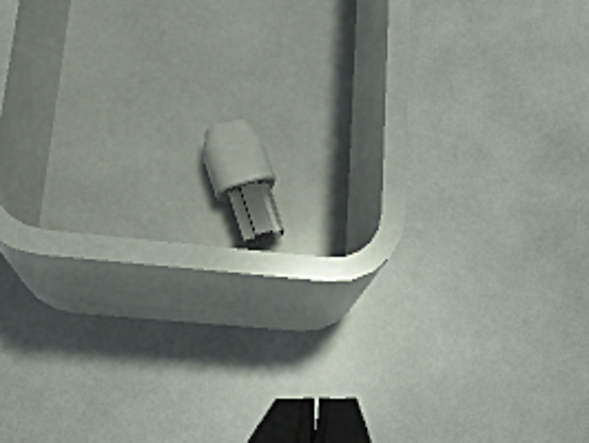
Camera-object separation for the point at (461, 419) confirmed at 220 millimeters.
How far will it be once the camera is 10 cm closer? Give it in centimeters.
12
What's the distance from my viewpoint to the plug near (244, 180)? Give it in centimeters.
22
